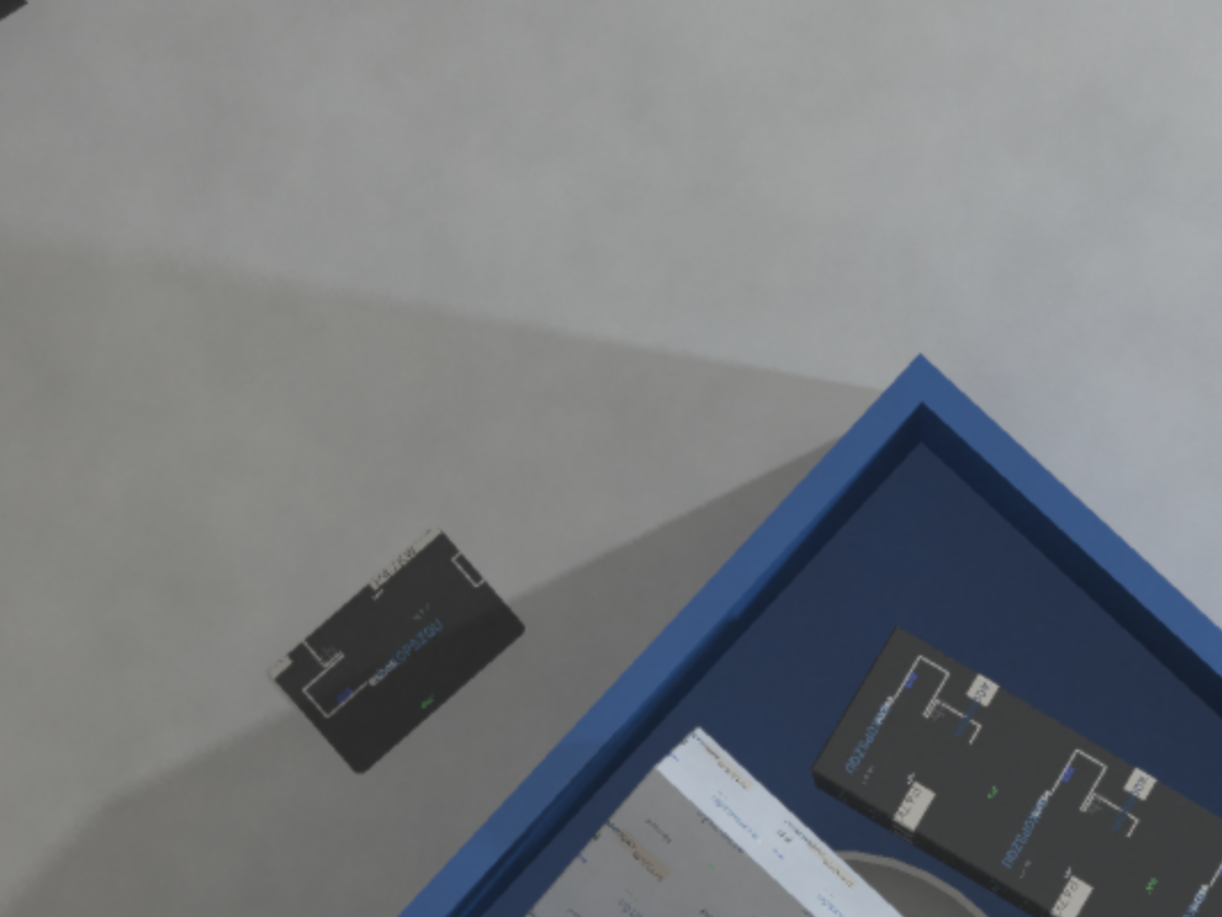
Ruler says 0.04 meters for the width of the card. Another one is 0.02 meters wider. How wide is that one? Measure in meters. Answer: 0.06
